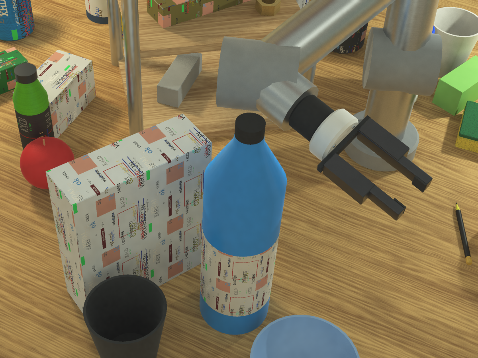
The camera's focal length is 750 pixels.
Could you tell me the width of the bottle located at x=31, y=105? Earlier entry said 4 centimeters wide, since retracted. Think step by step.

Distance from the camera ~ 105.0 cm
Edges: (14, 108), (48, 101)
Size in the image = sqrt((48 - 14)**2 + (108 - 101)**2) = 35 px
True size = distance from the camera * size in the image / focal length = 105.0 * 35 / 750 = 4.9 cm
